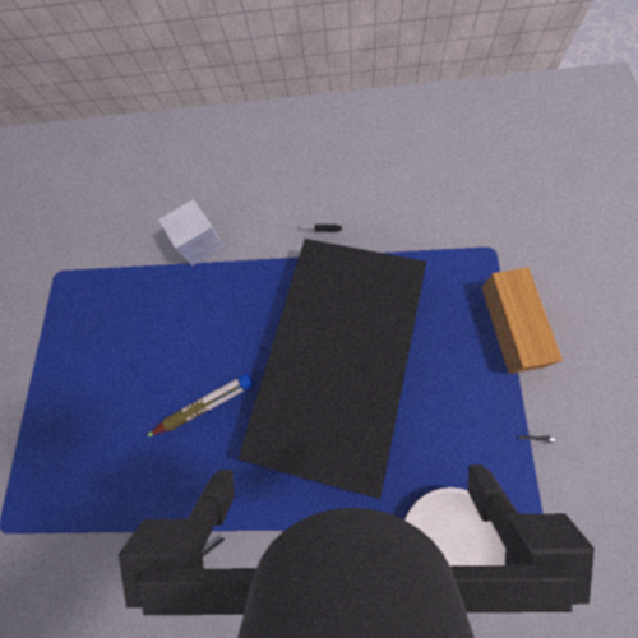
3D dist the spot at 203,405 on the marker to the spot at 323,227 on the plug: 23cm.
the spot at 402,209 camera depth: 44cm.
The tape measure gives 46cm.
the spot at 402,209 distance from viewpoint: 46cm.
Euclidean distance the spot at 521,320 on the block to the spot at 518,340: 2cm.
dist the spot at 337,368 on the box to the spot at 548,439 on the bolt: 21cm.
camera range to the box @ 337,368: 37cm.
